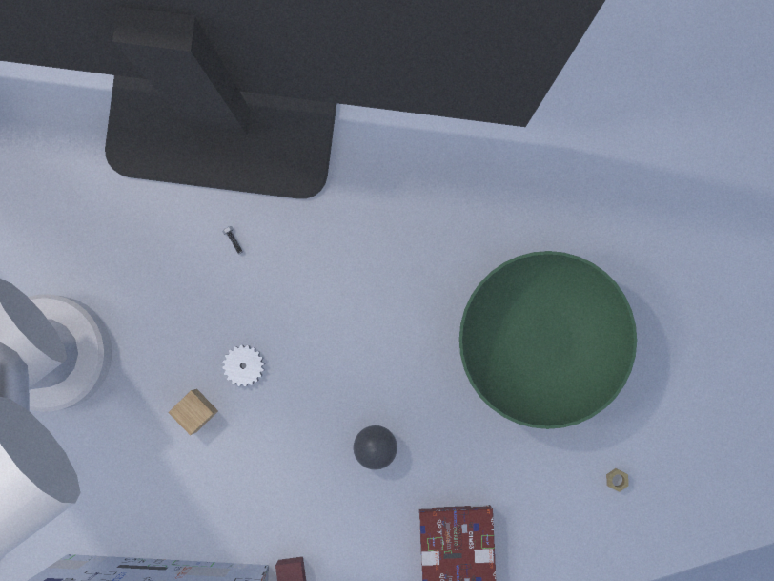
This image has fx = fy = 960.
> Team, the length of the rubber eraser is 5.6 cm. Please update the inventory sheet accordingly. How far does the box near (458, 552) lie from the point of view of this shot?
92.5 cm
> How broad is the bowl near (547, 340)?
16.5 cm
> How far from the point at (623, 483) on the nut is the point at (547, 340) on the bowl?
15.9 cm
